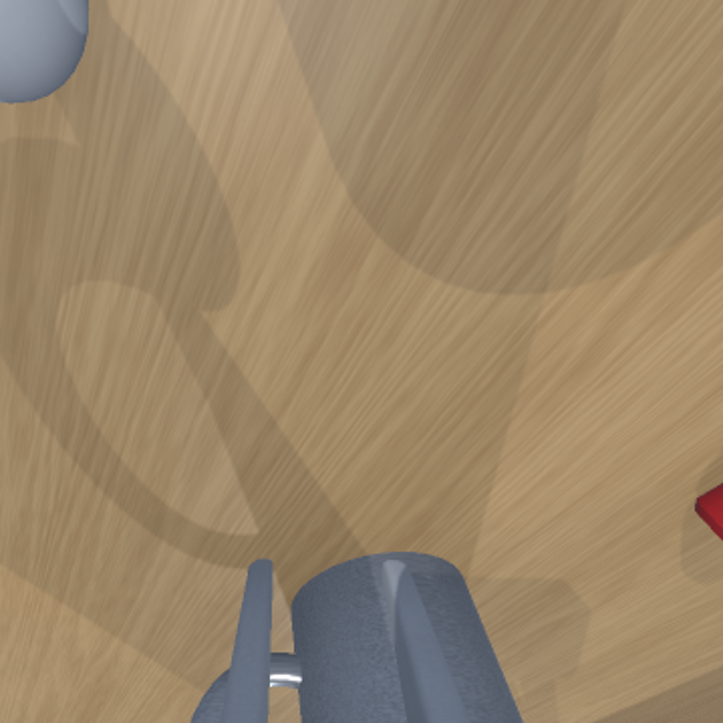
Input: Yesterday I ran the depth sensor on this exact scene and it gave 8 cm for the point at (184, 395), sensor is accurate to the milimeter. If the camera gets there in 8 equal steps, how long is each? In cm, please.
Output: 1cm.
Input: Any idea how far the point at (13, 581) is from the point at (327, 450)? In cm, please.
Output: 8.6cm.
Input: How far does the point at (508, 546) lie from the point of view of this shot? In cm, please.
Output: 12.7cm.
